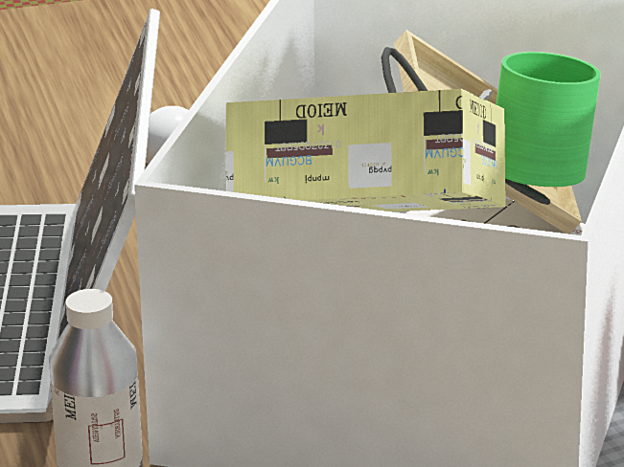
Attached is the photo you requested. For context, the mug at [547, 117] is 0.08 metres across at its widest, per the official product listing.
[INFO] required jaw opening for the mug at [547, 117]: 0.08 metres.
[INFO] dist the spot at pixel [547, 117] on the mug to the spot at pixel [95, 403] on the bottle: 0.46 metres.
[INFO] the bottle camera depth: 2.1 metres.
